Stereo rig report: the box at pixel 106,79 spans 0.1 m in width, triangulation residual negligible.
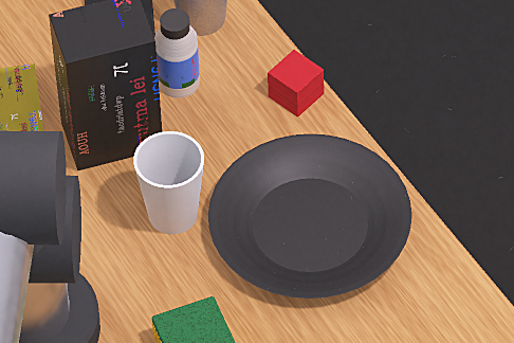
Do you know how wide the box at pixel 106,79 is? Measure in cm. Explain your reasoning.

Physical span = 10.0 cm (given)
So the width is 10.0 cm.
